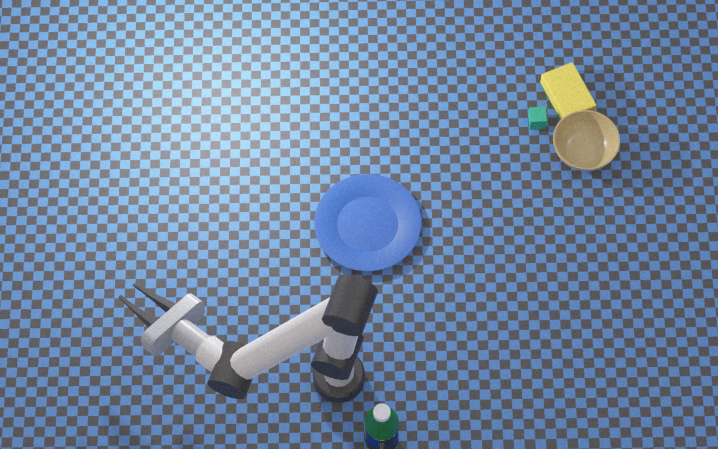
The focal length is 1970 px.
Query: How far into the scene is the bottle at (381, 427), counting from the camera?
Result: I'd say 11.5 feet.
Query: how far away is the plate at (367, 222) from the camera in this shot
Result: Its depth is about 12.5 feet.
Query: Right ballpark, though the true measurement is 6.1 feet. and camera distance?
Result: Using the given value, 6.1 feet.
